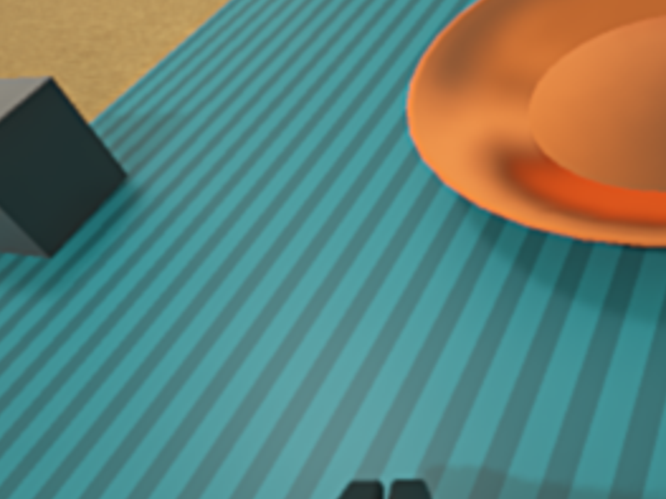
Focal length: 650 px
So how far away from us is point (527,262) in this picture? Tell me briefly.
Roughly 197 millimetres from the viewpoint.
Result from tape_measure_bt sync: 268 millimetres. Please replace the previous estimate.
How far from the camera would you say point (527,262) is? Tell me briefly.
268 millimetres.
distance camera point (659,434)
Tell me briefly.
194 millimetres from the camera.
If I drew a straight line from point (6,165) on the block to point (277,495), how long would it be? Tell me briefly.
Straight line: 249 millimetres.
